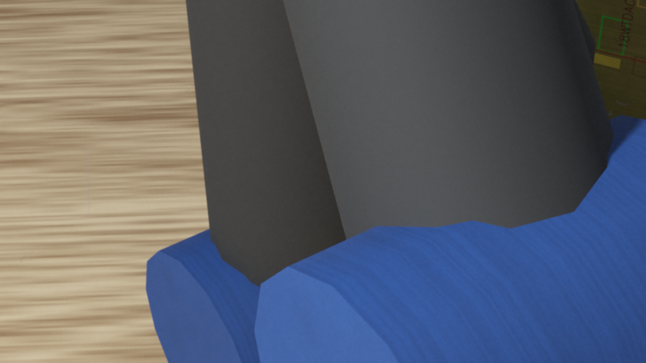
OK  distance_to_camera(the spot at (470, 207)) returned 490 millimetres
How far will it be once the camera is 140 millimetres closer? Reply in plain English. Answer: It works out to 350 millimetres.
